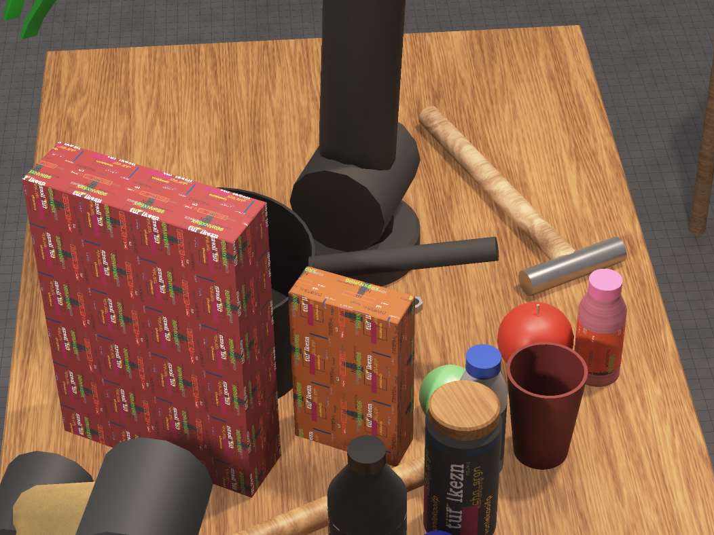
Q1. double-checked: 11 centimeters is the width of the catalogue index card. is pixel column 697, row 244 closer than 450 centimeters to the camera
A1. Yes

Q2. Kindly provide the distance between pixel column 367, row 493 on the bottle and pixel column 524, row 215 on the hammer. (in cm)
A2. 52 centimeters

